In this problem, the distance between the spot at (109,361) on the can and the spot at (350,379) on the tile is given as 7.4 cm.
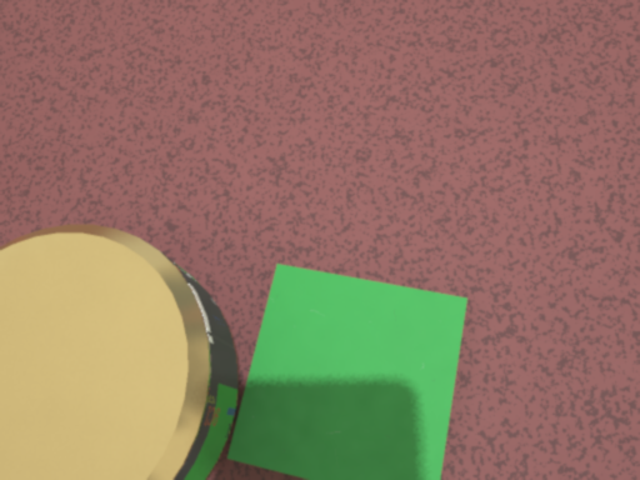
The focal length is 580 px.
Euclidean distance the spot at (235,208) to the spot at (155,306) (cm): 6.2
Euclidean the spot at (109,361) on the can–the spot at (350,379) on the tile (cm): 7.4
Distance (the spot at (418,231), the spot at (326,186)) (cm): 3.8
